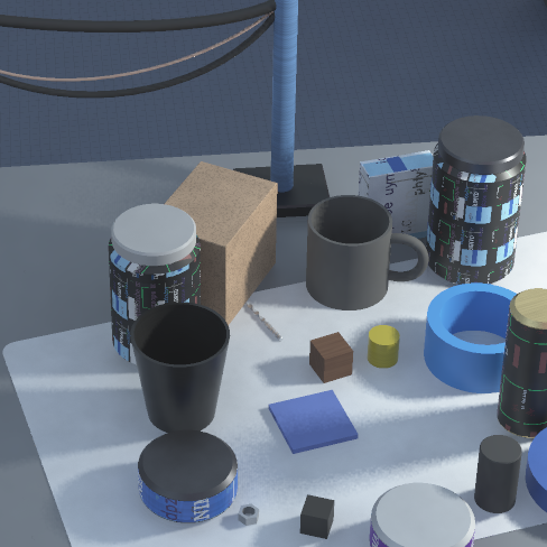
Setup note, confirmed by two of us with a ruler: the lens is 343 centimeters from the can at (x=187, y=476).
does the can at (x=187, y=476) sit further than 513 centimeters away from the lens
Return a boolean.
False
